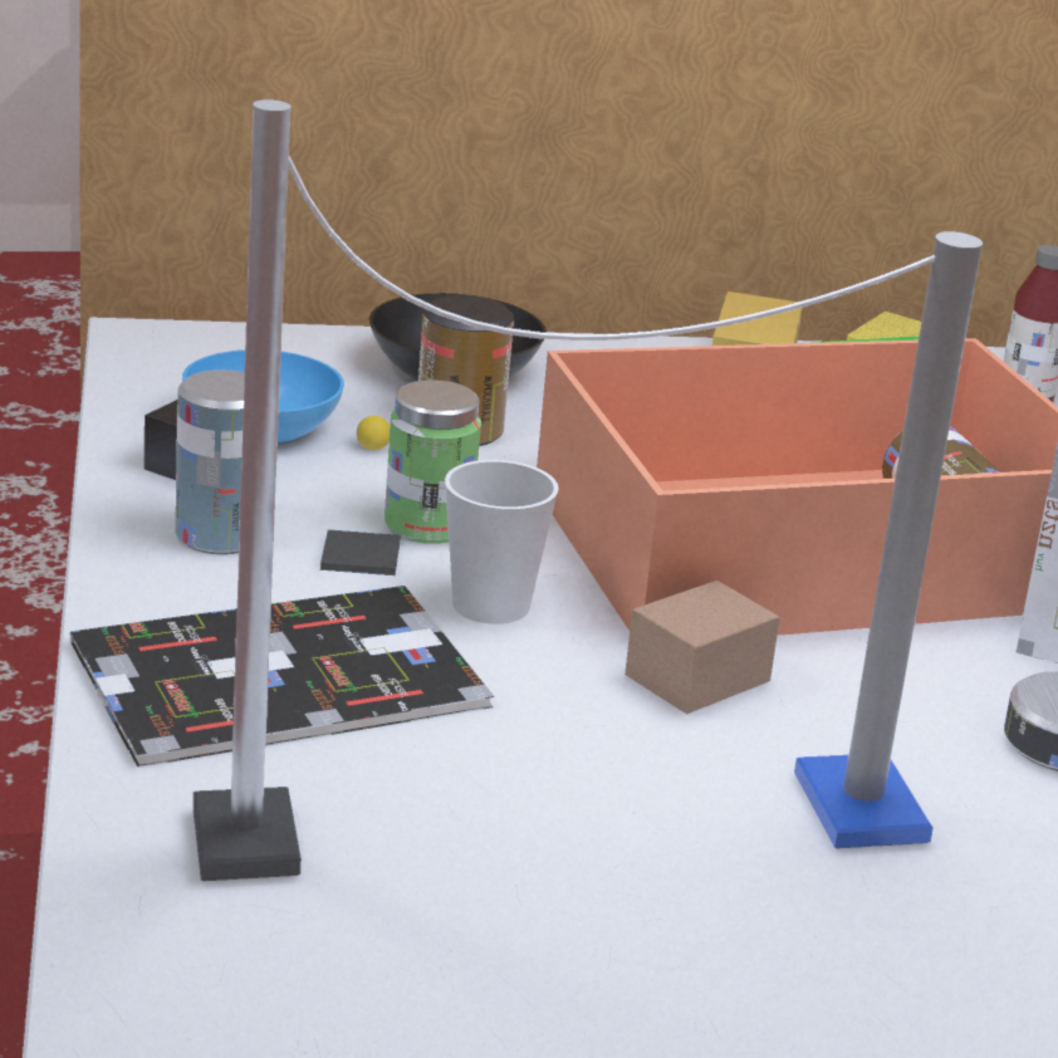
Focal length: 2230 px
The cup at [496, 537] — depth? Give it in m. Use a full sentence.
The range from the camera to the cup at [496, 537] is 1.55 m.

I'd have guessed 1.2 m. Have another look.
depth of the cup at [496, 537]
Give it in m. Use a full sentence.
The cup at [496, 537] sits 1.55 m from the camera.

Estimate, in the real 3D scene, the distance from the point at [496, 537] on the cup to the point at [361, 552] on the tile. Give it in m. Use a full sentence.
The segment joining the point at [496, 537] on the cup and the point at [361, 552] on the tile has a length of 0.15 m.

